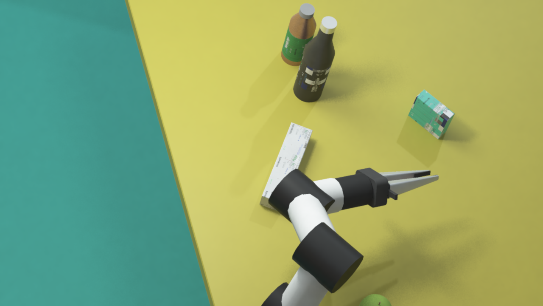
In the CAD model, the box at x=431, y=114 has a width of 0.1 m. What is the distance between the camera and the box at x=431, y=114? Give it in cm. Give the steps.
True span ≈ 10.0 cm (your figure)
Opposite edges: (414, 101), (447, 127)
Apparent span = √((447 − 414)² + (127 − 101)²) = 42 px
Focal length ≈ 1340 px
Depth = focal length × true span / apparent span = 1340 × 10.0 / 42 = 319.0 cm
